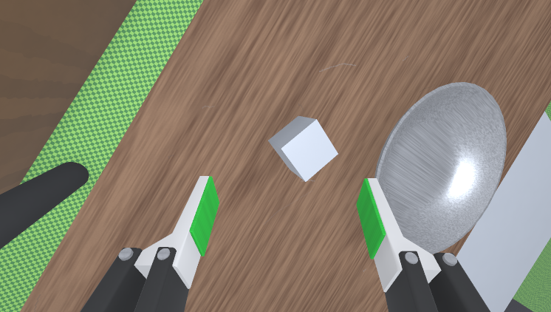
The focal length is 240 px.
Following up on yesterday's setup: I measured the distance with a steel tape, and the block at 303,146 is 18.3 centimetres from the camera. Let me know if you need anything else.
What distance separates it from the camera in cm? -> 18.3 cm
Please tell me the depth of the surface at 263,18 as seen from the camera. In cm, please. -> approximately 18.7 cm
